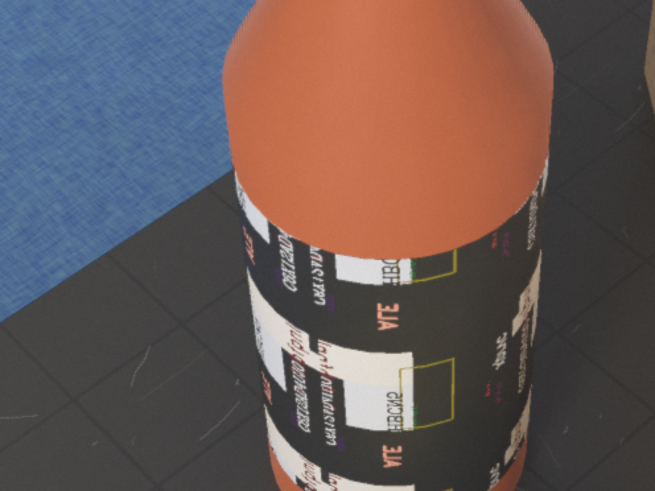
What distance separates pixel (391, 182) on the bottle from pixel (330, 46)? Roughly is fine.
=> 3 centimeters.
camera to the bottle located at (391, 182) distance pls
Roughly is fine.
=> 32 centimeters.
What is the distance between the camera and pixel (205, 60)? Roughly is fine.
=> 147 centimeters.
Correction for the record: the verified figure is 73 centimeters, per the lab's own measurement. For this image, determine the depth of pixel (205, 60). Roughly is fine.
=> 73 centimeters.
